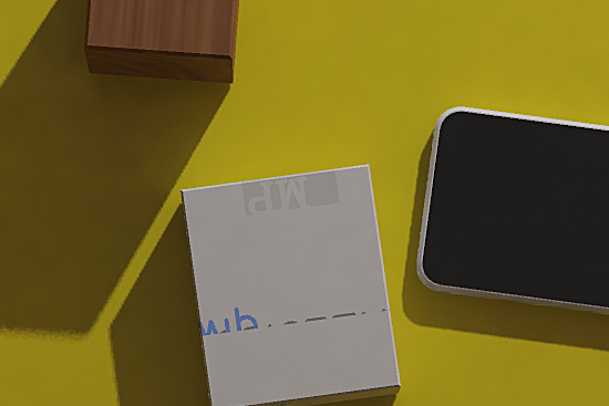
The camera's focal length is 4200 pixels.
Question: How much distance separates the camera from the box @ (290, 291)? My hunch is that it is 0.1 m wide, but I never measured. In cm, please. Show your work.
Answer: Physical span: about 7.1 cm
Opposite edges: (195, 304), (384, 278)
Span in pixels = sqrt((384 - 195)^2 + (304 - 278)^2) = 191 px
Distance = focal length * physical span / span in pixels = 4200 * 7.1 / 191 = 156.1 cm
